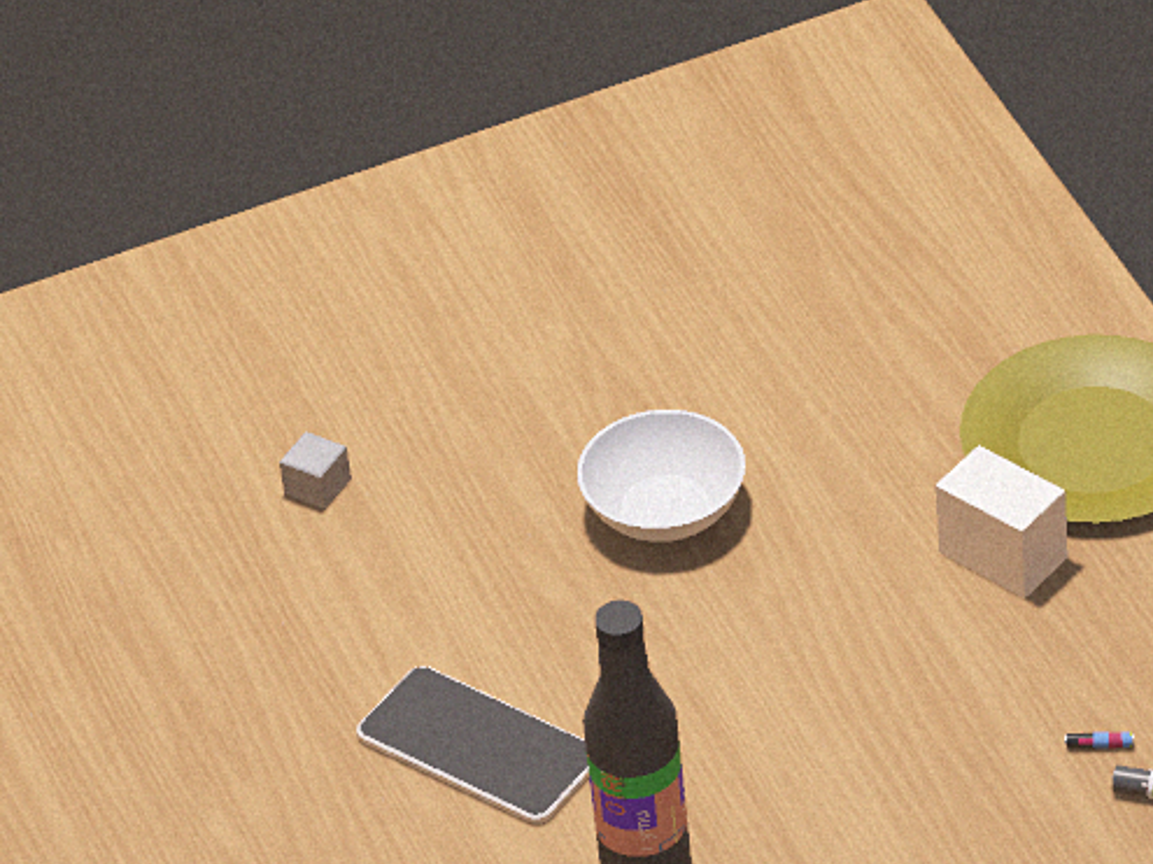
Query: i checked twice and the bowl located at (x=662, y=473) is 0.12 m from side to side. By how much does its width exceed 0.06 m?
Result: 0.06 m
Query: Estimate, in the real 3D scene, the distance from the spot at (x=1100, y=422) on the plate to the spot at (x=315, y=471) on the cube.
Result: 0.58 m
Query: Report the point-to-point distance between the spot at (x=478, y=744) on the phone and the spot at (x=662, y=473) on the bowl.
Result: 0.3 m
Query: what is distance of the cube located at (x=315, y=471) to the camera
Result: 4.56 m
